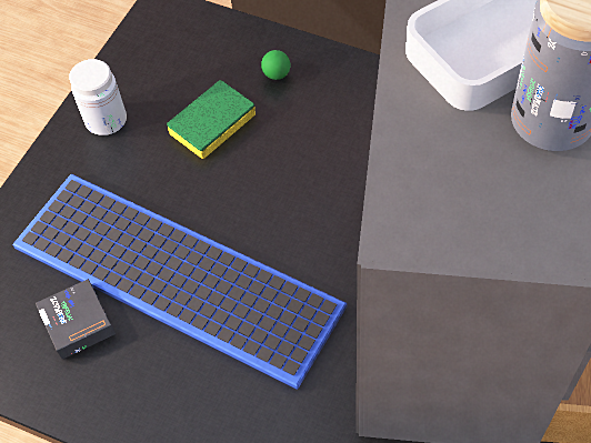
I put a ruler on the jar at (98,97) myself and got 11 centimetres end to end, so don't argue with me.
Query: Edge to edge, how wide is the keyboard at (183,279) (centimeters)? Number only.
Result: 13
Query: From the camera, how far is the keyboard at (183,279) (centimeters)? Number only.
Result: 123.5
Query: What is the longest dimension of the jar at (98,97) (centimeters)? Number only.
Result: 11
